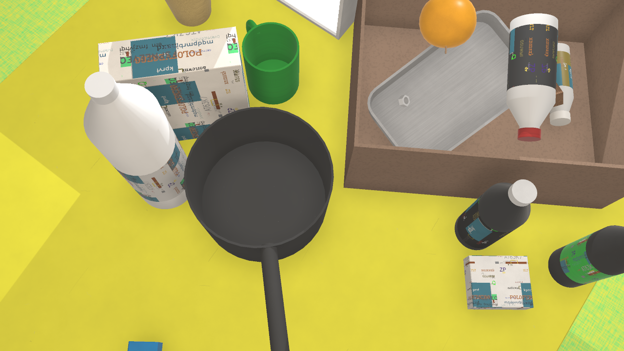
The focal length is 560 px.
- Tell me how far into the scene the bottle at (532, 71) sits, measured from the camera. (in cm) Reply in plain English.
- Seen from the camera, the bottle at (532, 71) lies at a depth of 74.3 cm.
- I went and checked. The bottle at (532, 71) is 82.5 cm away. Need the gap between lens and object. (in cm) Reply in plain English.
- The distance from the camera to the bottle at (532, 71) is 82.5 cm.
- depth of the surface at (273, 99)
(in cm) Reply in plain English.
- The surface at (273, 99) has a depth from the camera of 98.8 cm.
